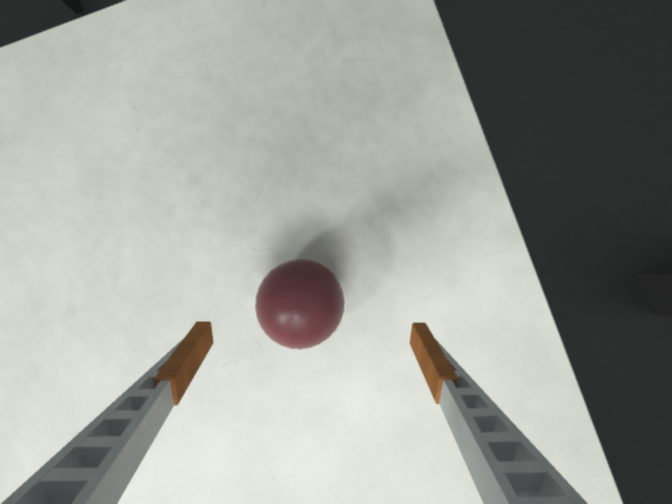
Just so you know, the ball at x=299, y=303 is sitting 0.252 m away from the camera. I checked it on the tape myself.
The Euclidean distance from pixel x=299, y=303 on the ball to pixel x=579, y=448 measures 0.38 m.
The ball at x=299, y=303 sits 0.252 m from the camera.
